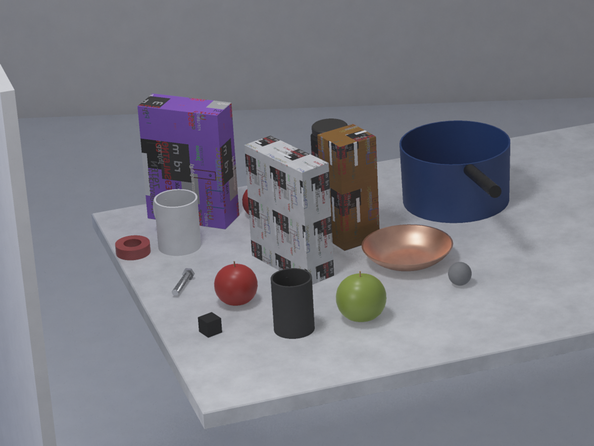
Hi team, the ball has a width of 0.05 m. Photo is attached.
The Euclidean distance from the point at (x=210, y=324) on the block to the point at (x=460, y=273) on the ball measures 0.56 m.
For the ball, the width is 0.05 m.
